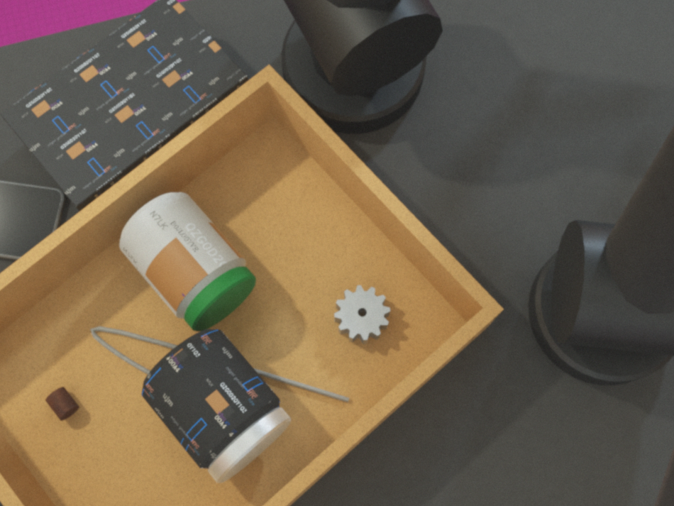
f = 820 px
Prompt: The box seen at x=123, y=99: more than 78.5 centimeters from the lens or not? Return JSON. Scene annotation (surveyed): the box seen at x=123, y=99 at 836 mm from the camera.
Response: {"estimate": true}

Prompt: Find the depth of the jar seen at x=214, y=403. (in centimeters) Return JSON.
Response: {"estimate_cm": 72.1}

